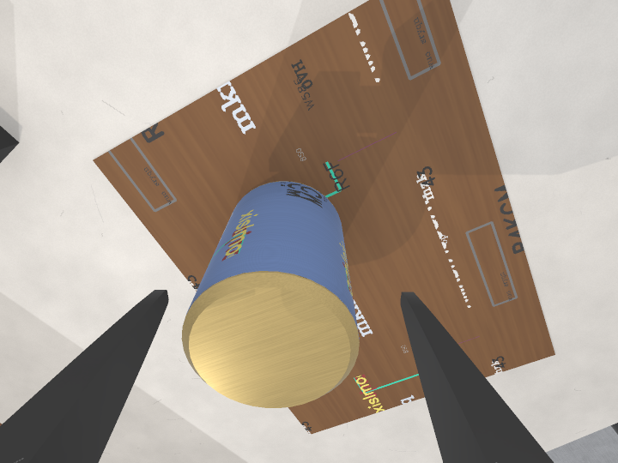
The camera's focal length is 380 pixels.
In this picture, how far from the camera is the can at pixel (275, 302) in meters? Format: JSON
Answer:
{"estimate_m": 0.144}
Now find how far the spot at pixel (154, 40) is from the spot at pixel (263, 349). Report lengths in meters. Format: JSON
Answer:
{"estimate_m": 0.17}
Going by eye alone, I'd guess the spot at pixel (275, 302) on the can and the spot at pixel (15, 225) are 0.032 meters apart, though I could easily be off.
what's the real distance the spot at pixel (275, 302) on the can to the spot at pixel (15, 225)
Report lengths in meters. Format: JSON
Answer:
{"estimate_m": 0.217}
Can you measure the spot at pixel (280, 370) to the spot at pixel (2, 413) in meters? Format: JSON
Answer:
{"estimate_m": 0.335}
